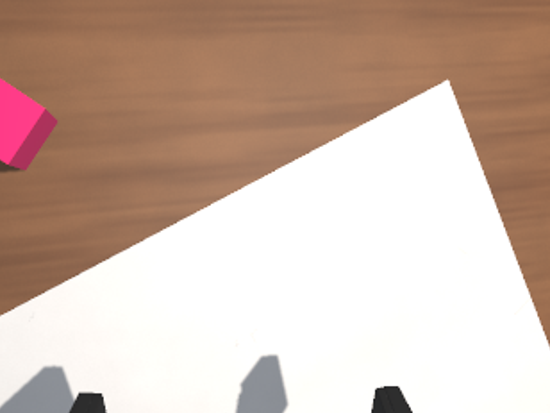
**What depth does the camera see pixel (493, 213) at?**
around 0.212 meters

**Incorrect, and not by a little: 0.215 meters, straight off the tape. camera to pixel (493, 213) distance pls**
0.215 meters

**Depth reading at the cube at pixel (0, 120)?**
around 0.142 meters

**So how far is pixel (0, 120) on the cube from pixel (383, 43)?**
around 0.147 meters

